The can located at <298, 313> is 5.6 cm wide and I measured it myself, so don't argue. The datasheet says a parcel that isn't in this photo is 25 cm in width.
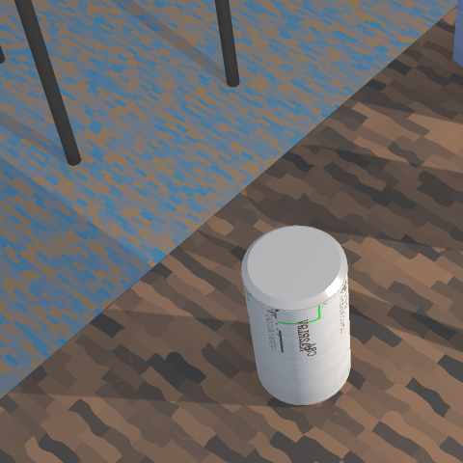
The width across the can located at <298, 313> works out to 5.6 cm.
